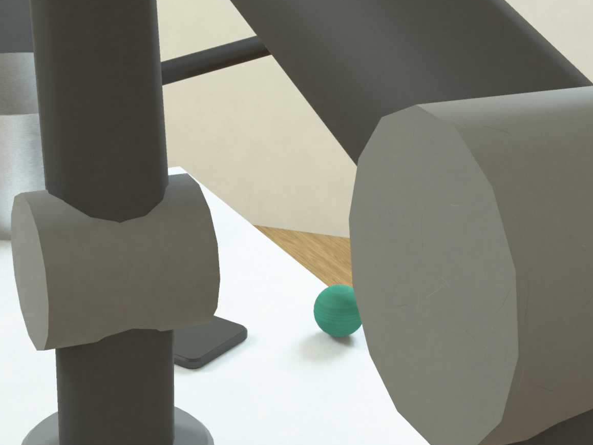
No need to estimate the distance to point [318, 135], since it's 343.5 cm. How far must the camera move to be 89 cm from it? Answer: 254.5 cm
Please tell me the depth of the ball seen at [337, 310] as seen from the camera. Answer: 101.3 cm
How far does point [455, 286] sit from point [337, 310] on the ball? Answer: 68.1 cm
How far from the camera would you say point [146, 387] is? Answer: 77.7 cm
